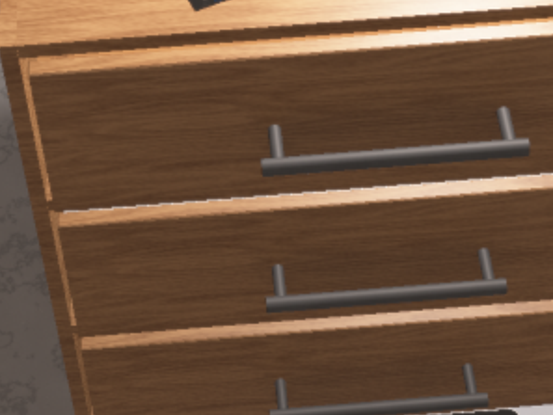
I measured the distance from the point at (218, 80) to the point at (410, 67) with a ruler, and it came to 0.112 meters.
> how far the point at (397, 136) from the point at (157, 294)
about 0.212 meters
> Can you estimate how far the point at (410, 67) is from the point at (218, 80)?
0.112 meters
